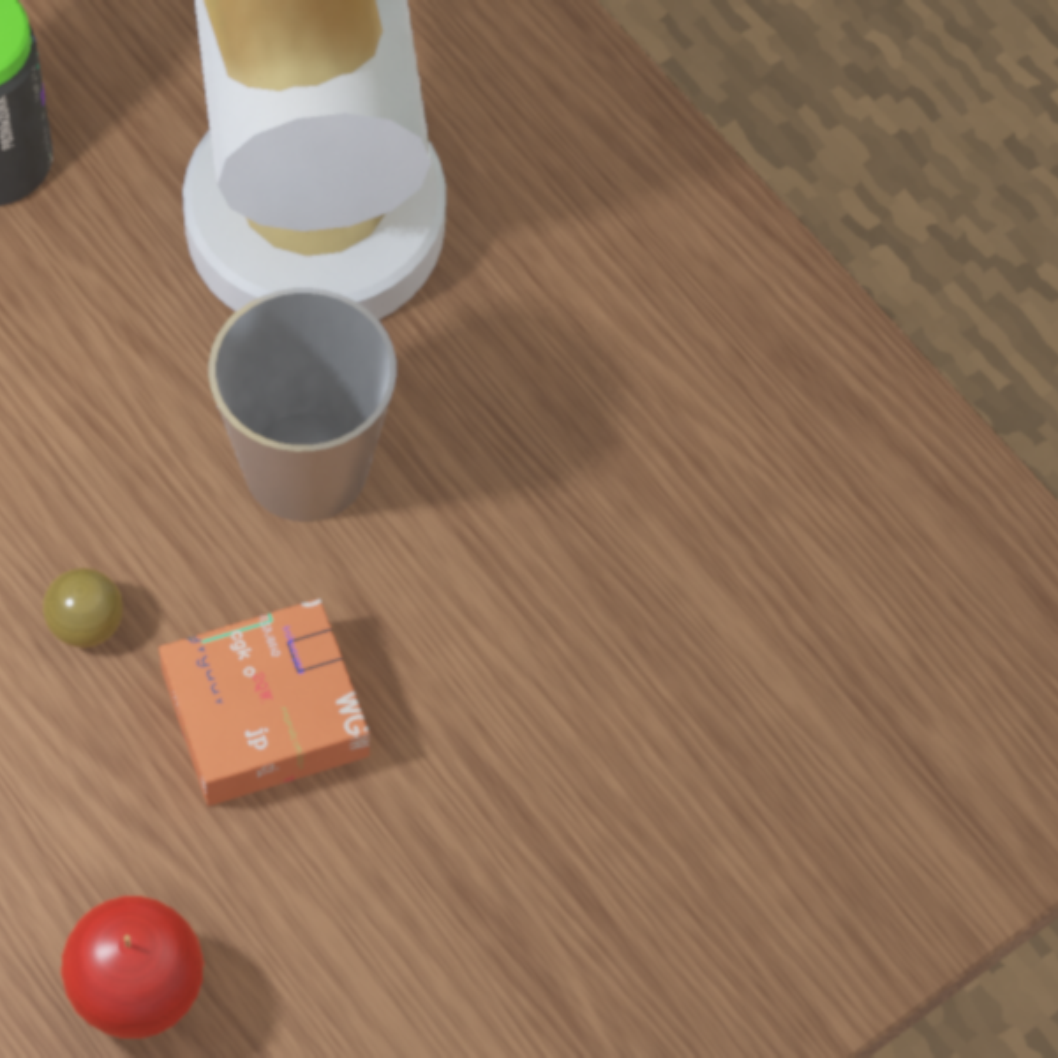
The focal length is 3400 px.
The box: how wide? 0.09 m
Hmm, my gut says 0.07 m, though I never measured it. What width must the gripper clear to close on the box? 0.09 m
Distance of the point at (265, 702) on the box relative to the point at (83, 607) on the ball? 0.1 m
